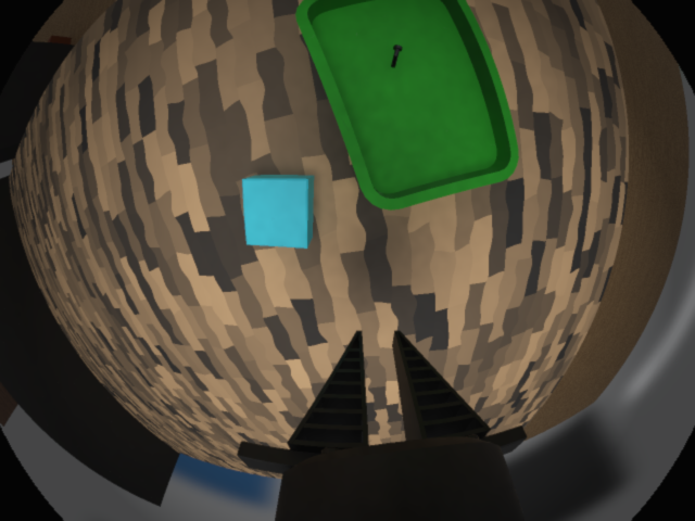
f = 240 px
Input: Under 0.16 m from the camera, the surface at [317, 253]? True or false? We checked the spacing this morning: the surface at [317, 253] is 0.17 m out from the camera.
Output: false
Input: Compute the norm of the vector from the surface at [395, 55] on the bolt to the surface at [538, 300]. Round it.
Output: 0.24 m
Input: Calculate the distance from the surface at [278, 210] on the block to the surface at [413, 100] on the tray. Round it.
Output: 0.11 m
